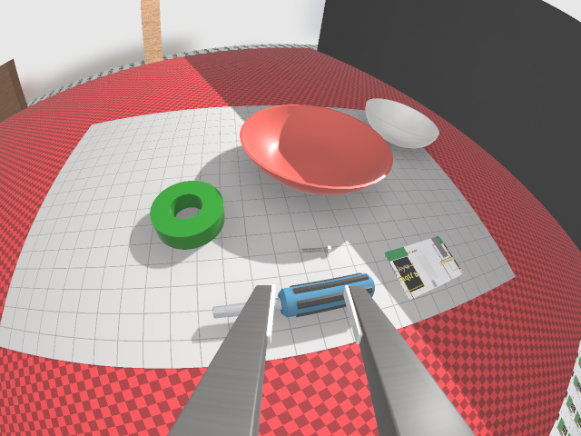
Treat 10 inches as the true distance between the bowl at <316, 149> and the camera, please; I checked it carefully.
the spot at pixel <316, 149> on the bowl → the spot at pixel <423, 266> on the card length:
6 inches
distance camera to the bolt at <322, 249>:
7 inches
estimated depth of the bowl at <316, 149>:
10 inches
